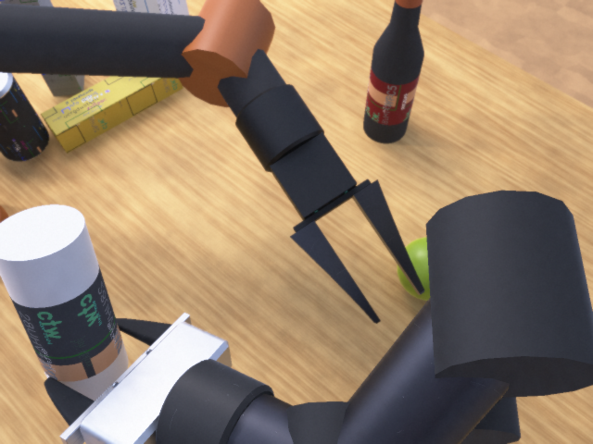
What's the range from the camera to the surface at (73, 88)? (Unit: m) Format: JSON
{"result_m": 0.821}
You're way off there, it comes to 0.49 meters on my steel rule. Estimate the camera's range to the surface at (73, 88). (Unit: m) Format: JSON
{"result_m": 0.49}
